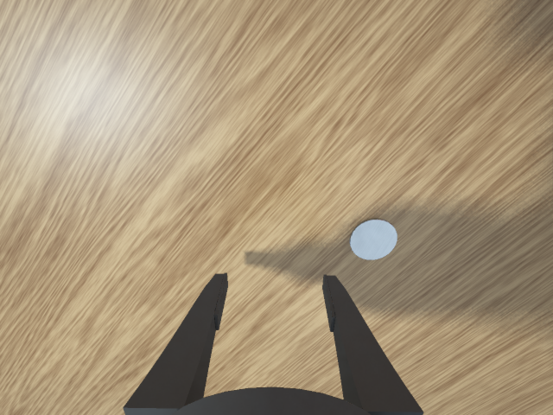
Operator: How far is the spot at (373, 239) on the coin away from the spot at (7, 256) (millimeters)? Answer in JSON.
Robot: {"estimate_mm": 195}
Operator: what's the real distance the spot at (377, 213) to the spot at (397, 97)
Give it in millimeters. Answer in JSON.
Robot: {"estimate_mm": 55}
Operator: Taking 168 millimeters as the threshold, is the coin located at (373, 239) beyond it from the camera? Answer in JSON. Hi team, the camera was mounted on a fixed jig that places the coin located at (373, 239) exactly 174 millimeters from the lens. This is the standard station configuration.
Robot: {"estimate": true}
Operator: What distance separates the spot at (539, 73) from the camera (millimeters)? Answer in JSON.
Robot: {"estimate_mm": 141}
